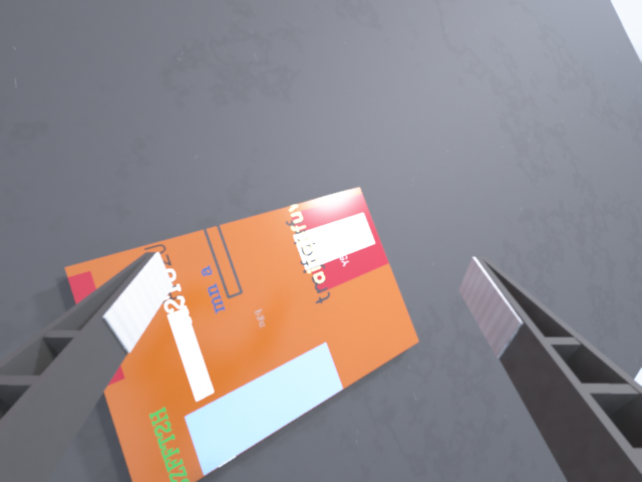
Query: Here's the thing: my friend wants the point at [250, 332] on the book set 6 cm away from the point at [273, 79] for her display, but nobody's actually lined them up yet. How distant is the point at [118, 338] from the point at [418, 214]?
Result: 25 cm
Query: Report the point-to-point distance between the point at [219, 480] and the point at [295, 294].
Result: 12 cm
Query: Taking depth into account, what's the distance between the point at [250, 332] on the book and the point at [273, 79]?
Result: 20 cm
